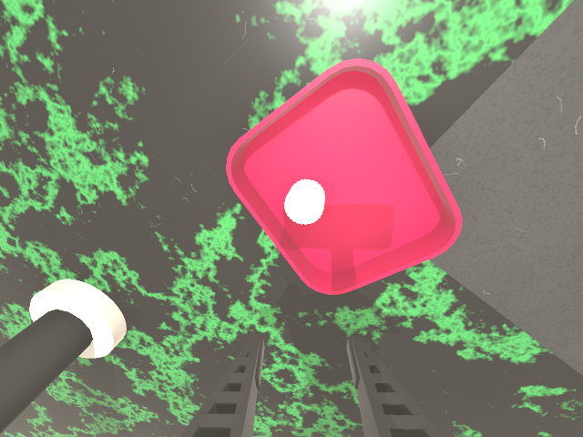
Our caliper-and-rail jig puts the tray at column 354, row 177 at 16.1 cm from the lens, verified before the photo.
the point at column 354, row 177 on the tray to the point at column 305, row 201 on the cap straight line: 3.6 cm.
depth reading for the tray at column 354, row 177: 16.1 cm.
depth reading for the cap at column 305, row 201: 15.4 cm.
